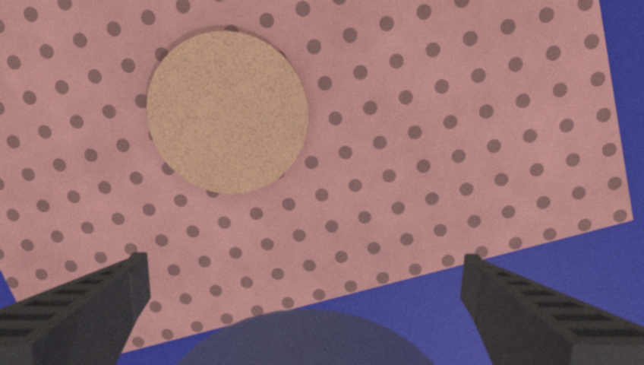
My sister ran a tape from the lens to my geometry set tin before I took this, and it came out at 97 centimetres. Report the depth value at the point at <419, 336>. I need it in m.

0.343

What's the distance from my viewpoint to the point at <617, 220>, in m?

0.315

